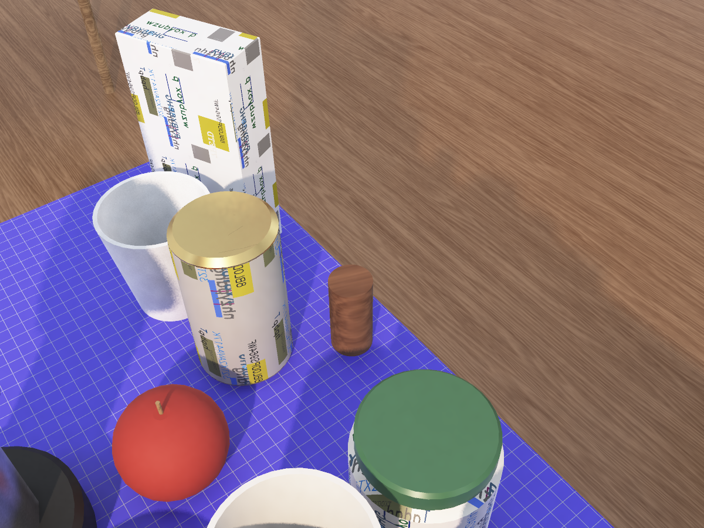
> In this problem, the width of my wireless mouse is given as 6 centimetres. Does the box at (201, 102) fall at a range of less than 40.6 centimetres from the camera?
no
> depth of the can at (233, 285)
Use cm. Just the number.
41.9
